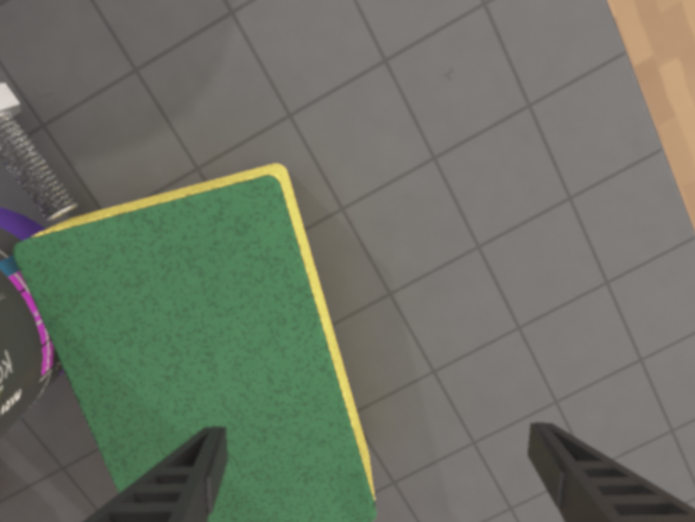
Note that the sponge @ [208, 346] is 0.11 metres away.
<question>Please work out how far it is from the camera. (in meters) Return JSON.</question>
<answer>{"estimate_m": 0.11}</answer>
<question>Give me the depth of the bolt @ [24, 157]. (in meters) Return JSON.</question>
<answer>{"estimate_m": 0.11}</answer>
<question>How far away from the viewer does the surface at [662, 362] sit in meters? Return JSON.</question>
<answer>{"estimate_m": 0.14}</answer>
